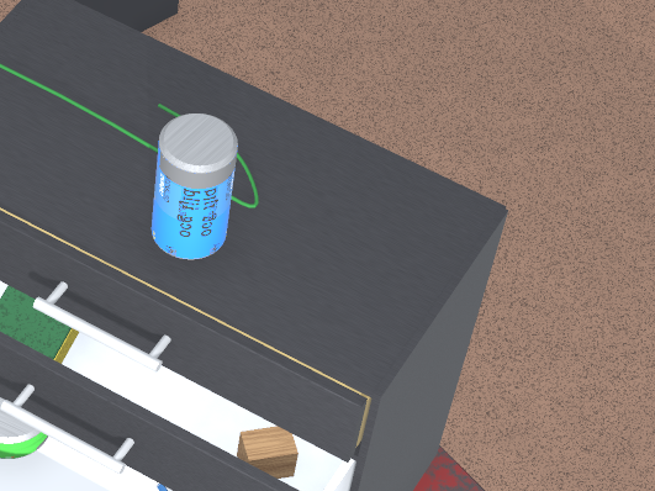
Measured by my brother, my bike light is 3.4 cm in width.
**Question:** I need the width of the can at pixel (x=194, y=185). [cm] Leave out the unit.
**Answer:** 6

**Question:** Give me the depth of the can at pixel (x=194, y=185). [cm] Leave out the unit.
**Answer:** 179

